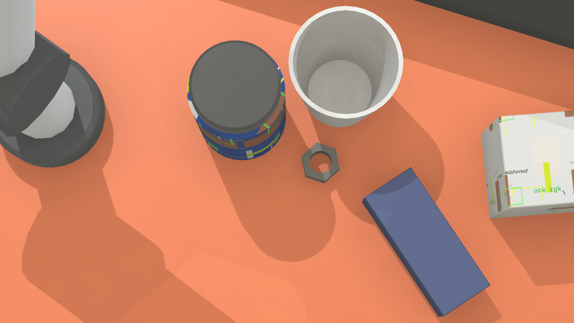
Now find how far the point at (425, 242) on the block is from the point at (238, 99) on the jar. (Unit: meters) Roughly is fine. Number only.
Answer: 0.18
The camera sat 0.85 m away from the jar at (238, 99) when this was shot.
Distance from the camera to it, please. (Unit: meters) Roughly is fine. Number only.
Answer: 0.85
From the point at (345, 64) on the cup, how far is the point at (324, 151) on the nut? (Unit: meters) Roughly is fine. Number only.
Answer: 0.07
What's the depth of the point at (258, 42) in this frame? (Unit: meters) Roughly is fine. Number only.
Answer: 1
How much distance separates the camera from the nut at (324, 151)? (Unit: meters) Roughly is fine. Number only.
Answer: 0.97
